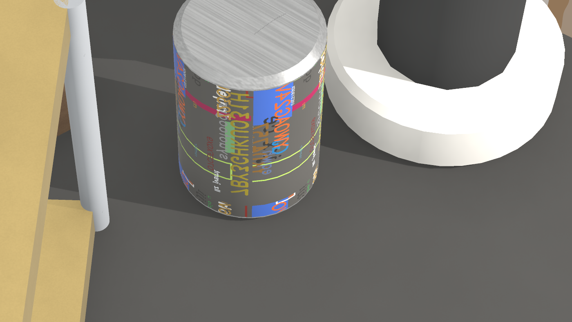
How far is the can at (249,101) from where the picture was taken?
726mm

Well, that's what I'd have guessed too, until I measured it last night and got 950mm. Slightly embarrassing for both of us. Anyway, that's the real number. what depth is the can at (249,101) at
950mm

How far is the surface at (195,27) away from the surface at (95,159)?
106mm

